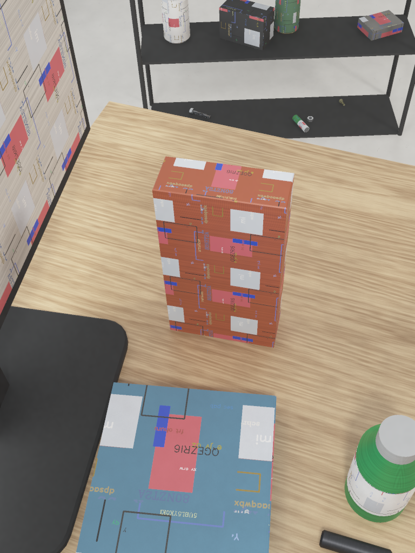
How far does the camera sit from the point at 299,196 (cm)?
72.8 cm
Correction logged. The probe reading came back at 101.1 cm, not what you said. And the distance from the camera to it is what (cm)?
101.1 cm
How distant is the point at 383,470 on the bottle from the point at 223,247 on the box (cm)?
27.4 cm
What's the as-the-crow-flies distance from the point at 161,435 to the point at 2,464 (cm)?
18.2 cm
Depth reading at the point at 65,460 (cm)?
74.5 cm
